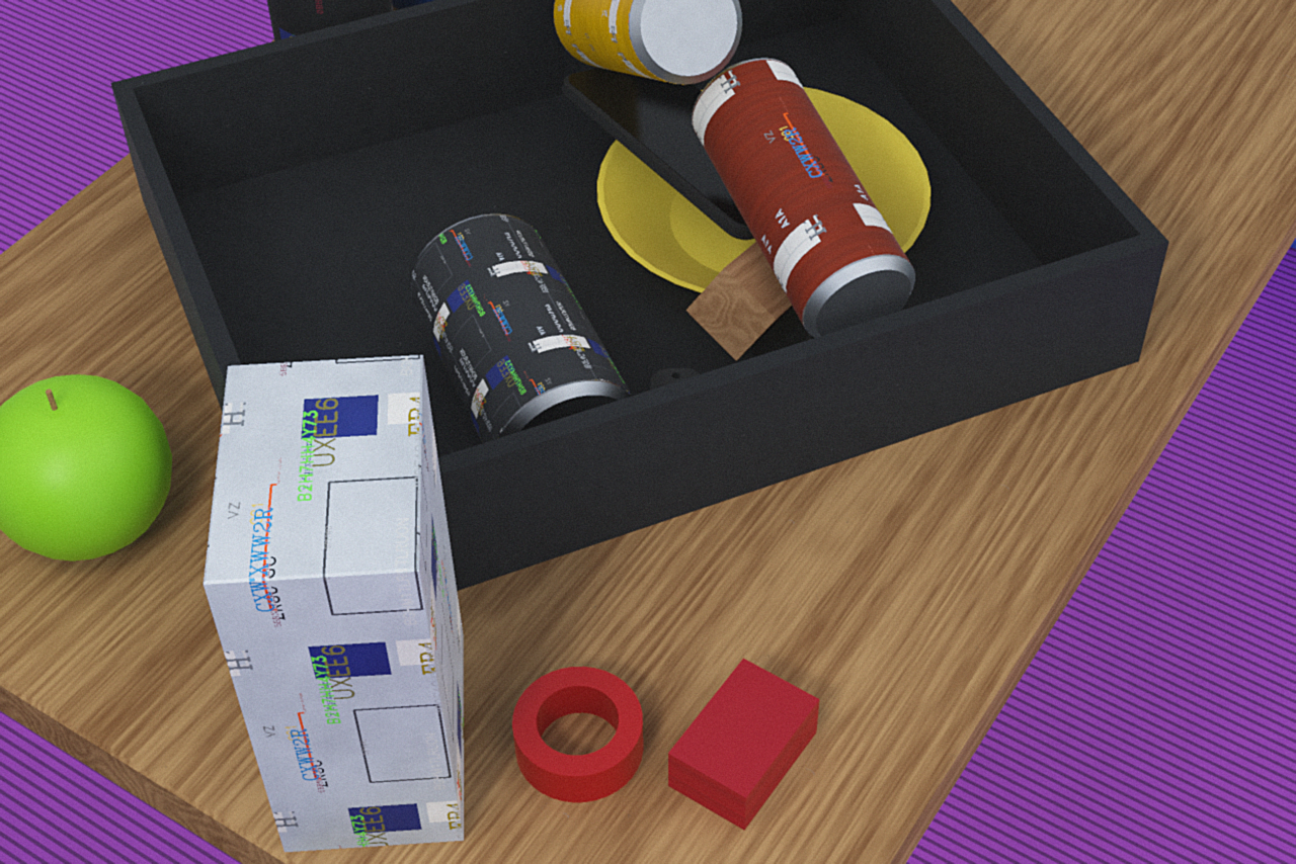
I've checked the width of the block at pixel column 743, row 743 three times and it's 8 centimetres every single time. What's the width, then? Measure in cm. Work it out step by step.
Actual span = 8.0 cm (given)
There's nothing to calculate: the width is 8.0 cm.
